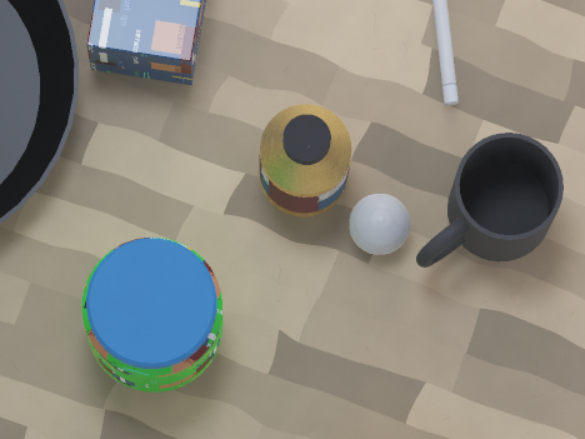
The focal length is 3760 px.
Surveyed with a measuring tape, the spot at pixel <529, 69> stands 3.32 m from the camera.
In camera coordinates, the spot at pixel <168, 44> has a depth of 3.22 m.
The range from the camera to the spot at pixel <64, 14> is 3.26 m.
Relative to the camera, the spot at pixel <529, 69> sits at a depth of 3.32 m.
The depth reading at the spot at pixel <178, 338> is 3.13 m.
